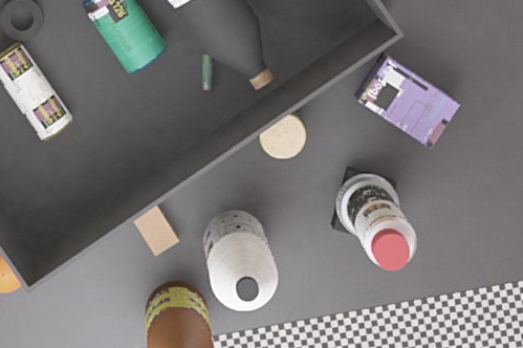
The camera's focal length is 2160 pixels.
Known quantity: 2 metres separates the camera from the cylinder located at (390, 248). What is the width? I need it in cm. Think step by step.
Distance = 200.0 cm (your figure)
Opposite edges: (375, 258), (404, 239)
Size in the image = √((404 − 375)² + (258 − 239)²) = 35 px
True size = distance × size in the image / focal length = 200.0 × 35 / 2160 = 3.2 cm
